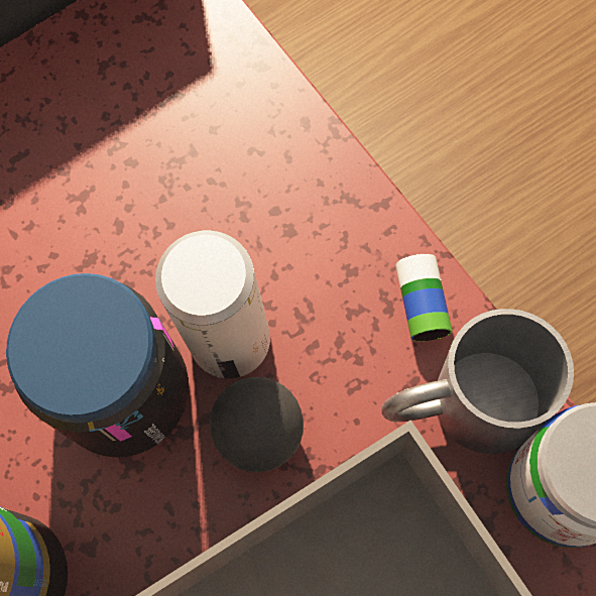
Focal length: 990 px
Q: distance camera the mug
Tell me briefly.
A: I'd say 61.2 centimetres.
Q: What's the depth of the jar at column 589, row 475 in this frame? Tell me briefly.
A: The depth is 48.9 centimetres.
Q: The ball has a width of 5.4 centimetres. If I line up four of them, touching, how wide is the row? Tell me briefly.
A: That comes to 21.6 centimetres.
